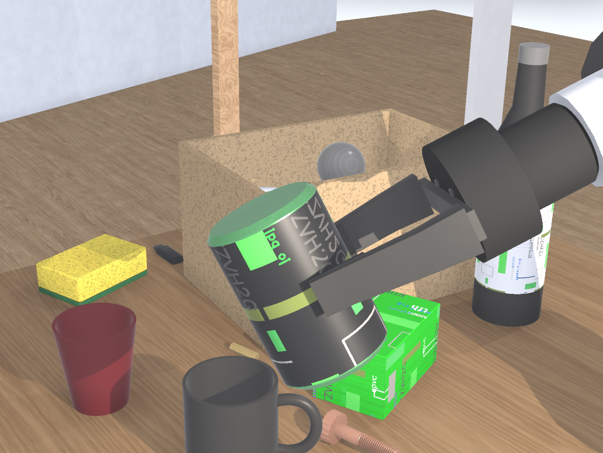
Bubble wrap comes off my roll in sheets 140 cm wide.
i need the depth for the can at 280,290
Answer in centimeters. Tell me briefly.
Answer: The camera sees the can at 280,290 at a depth of 52.9 centimeters.
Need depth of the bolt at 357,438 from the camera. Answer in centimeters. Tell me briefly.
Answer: The bolt at 357,438 has a depth from the camera of 77.9 centimeters.
